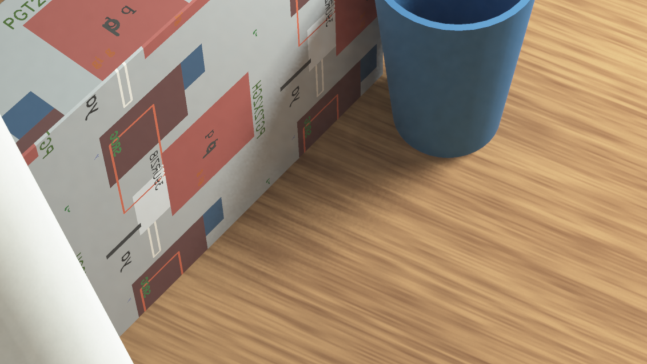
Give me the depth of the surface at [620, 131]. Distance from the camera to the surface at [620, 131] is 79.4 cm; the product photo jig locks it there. That's 79.4 cm.
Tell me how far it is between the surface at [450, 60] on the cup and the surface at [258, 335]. It comes to 14 cm.
